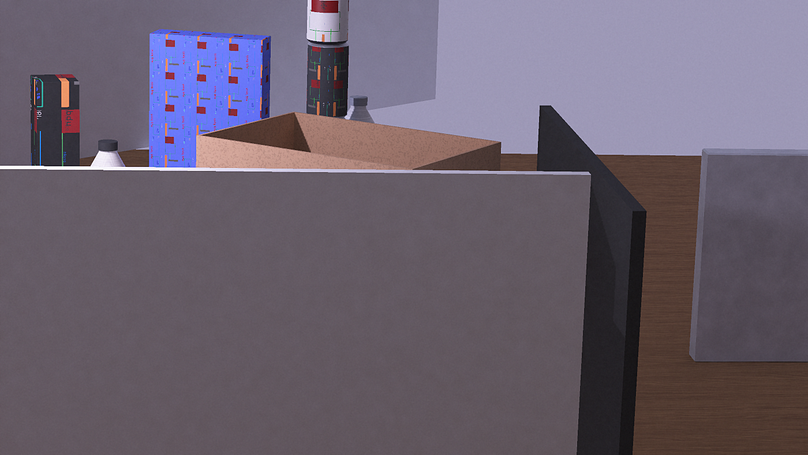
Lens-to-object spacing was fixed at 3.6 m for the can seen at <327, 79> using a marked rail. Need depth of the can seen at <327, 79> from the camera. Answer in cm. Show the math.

Depth ≈ 360.0 cm (given)
So the depth is 360.0 cm.
